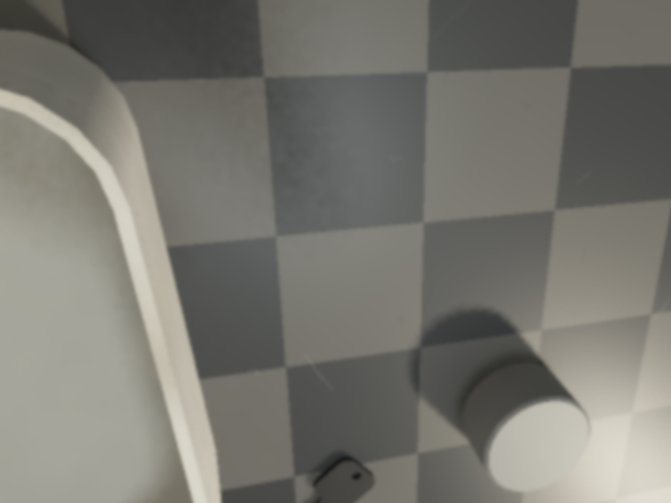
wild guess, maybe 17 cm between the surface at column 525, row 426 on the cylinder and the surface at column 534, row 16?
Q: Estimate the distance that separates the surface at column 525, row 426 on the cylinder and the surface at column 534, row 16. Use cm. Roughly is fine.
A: Measured point to point, the surface at column 525, row 426 on the cylinder and the surface at column 534, row 16 are 15 cm apart.
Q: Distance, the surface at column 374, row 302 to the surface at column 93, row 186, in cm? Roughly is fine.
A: In the real scene, the surface at column 374, row 302 and the surface at column 93, row 186 are separated by 10 cm, point to point.
